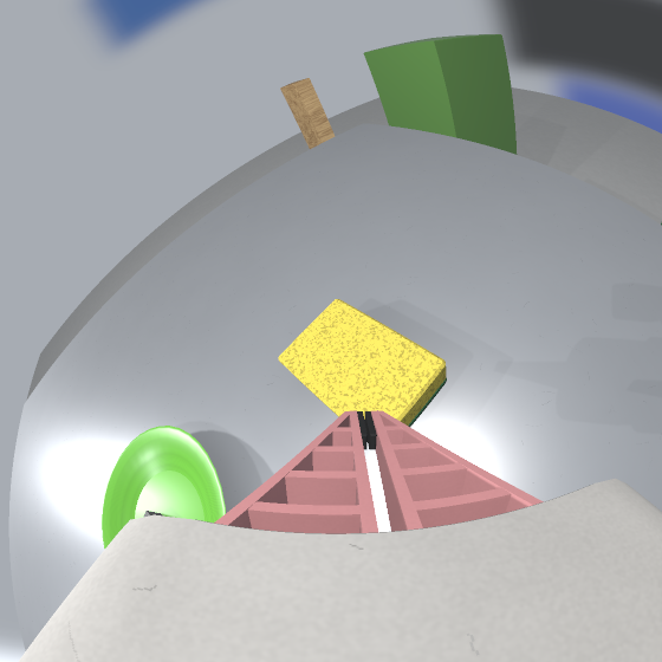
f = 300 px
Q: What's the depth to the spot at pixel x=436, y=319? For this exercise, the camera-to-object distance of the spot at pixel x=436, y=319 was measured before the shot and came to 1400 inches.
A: 1400 inches can't be right. It looks like about 8.9 inches.
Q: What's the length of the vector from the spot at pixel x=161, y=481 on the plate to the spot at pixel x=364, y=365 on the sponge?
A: 8.7 inches
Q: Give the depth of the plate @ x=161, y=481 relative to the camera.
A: 8.8 inches
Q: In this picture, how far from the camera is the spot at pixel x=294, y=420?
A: 8.7 inches
